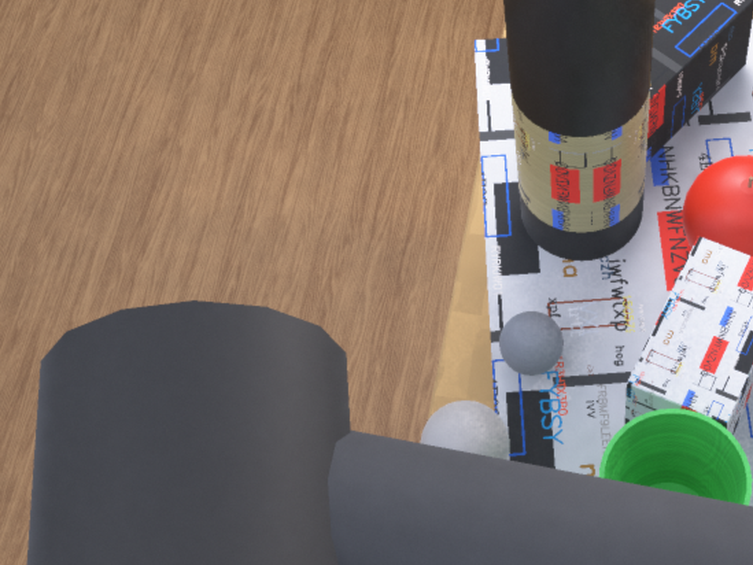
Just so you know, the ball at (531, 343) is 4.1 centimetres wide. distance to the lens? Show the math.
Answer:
True span: about 4.1 cm (as stated)
Endpoints: (499, 343), (563, 343)
Apparent span = 563 - 499 = 64 px
Focal length: about 1420 px
Distance = focal length * true span / apparent span = 1420 * 4.1 / 64 = 91.0 cm
